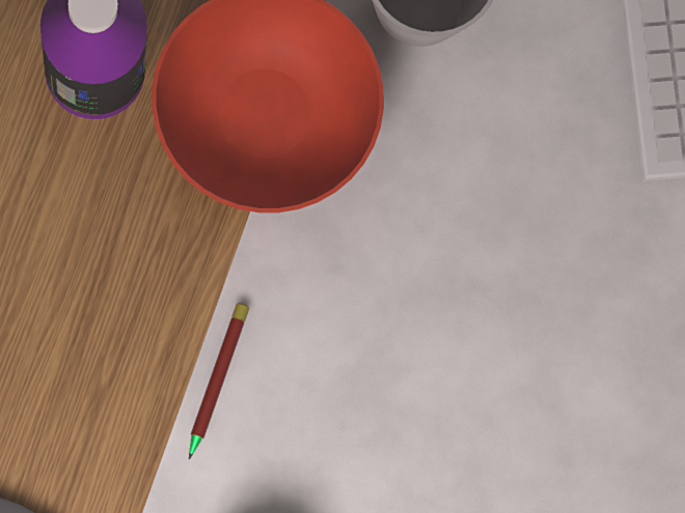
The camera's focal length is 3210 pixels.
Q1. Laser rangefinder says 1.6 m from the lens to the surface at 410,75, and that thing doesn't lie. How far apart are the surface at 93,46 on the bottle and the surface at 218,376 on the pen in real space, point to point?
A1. 0.2 m

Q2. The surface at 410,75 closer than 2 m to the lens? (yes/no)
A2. yes

